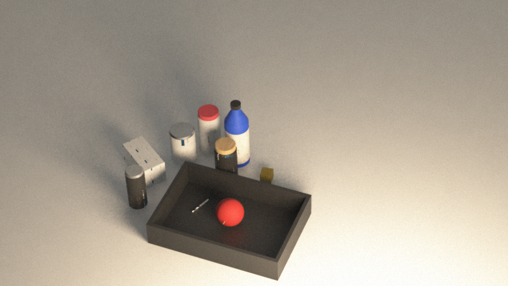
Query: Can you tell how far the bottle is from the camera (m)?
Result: I'd say 3.53 metres.
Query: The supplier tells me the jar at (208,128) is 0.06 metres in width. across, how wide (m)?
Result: I'll go with the given 0.06 metres.
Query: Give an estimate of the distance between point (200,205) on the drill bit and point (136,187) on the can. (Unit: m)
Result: 0.18 metres
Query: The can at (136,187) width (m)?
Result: 0.05 metres
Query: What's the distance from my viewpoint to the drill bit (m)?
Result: The depth is 3.32 metres.
